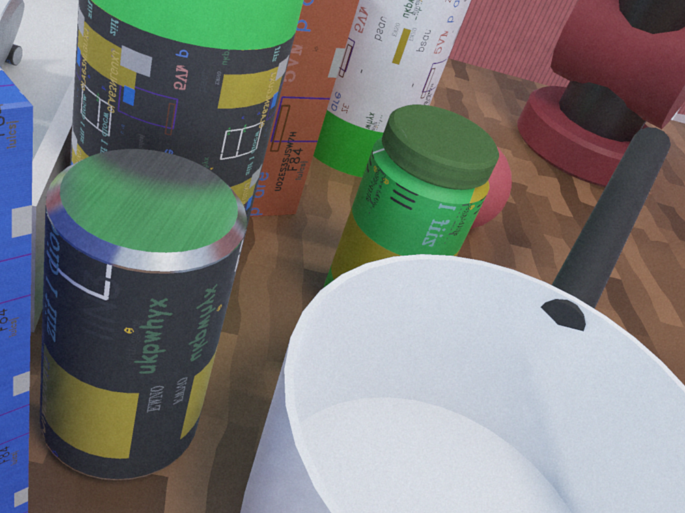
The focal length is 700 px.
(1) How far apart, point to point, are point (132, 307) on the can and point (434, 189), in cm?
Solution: 16.1 centimetres
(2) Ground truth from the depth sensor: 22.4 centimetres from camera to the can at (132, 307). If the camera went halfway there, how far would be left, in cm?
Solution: 11.2 centimetres
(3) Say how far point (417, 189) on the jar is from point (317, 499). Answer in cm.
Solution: 17 centimetres
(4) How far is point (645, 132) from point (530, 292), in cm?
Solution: 16.5 centimetres
